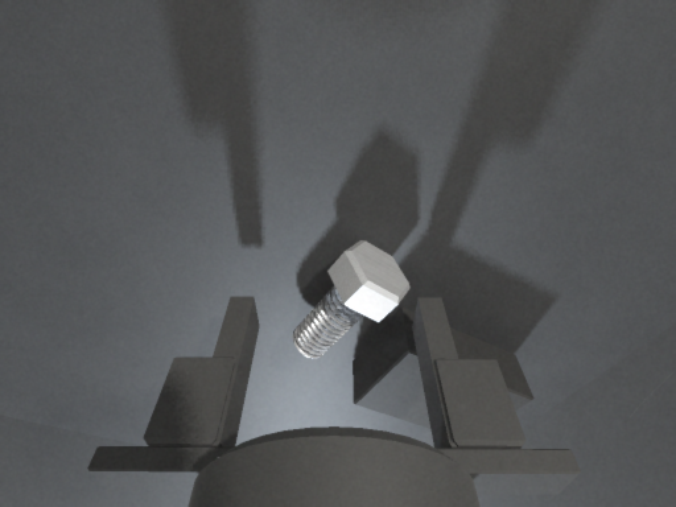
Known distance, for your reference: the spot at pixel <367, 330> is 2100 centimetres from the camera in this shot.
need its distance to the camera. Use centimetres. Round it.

That 2100 centimetres doesn't fit this picture. I'd estimate 17 centimetres.

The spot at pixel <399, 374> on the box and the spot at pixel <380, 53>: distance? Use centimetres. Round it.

11 centimetres

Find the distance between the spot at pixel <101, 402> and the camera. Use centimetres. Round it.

21 centimetres

